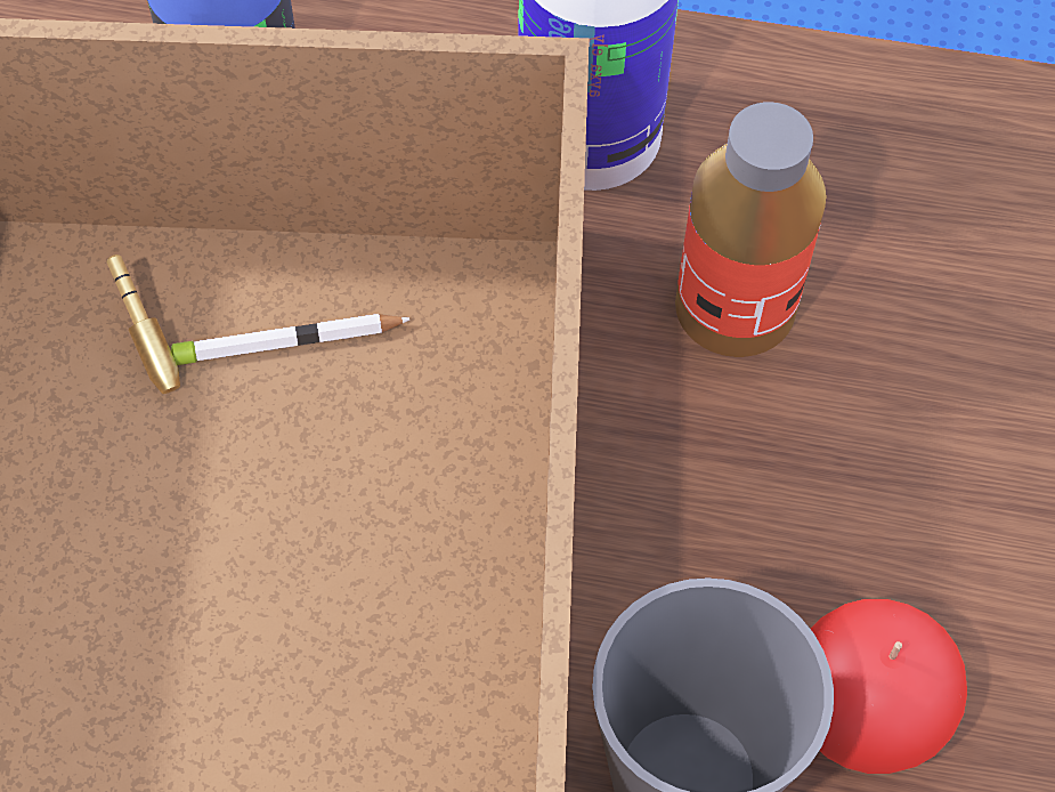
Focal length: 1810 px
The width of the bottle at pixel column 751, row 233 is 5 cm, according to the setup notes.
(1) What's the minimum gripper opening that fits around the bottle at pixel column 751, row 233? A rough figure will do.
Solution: 5 cm.
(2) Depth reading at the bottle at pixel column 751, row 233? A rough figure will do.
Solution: 69 cm.
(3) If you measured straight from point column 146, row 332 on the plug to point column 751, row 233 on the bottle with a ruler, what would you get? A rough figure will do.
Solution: 25 cm.
